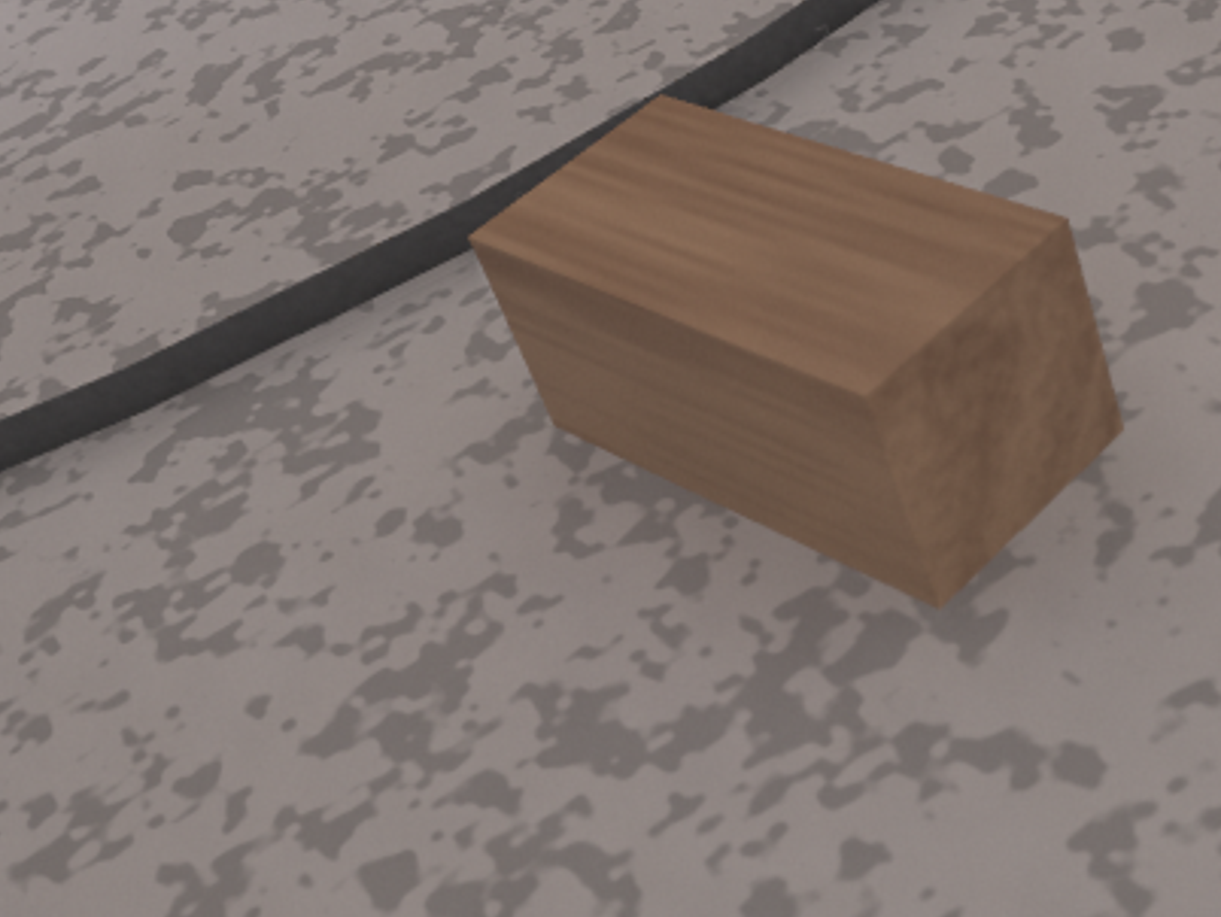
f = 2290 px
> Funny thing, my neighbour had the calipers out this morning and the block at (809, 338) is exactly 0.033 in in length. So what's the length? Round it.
It looks closer to 2 in, so I'd double-check that 0.033 in.
